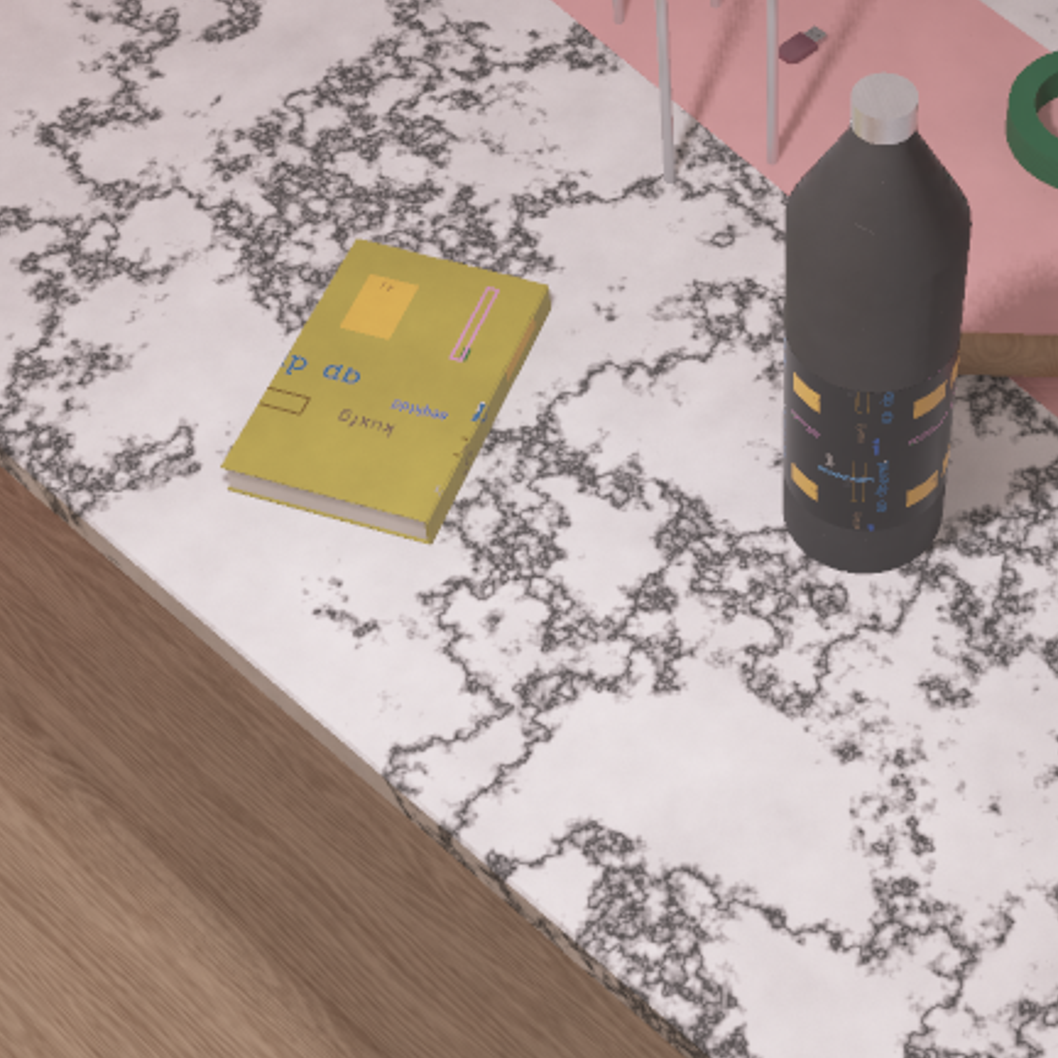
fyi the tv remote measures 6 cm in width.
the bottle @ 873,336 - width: 8.4 cm
